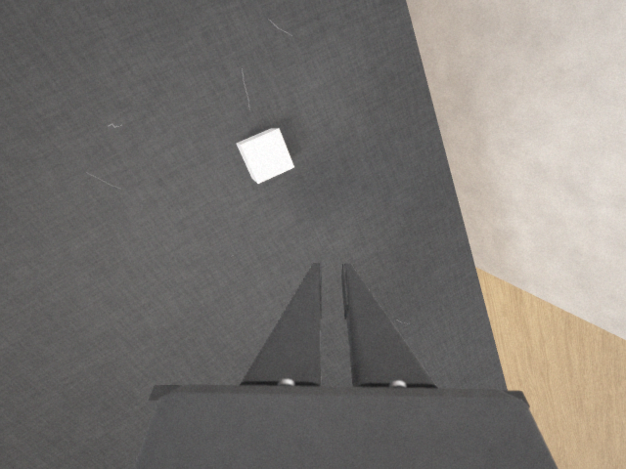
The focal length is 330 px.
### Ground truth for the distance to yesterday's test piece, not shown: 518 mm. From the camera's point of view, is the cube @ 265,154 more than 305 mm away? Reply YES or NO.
NO

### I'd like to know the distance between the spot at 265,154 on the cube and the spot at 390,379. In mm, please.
about 173 mm

